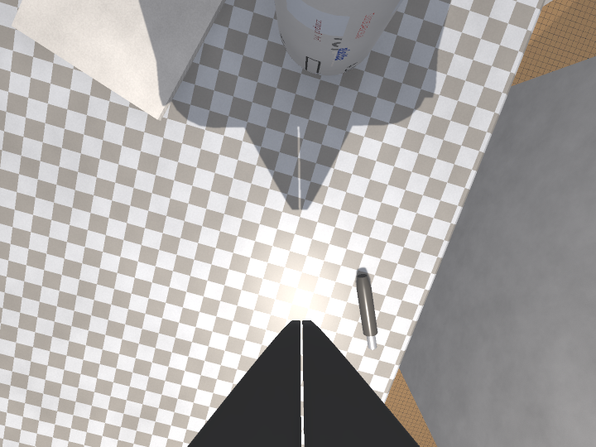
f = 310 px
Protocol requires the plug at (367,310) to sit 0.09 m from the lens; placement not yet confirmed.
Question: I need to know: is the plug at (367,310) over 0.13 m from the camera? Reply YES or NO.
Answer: YES

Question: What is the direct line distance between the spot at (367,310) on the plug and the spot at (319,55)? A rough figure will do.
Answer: 0.14 m

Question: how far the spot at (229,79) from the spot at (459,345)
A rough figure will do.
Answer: 0.65 m

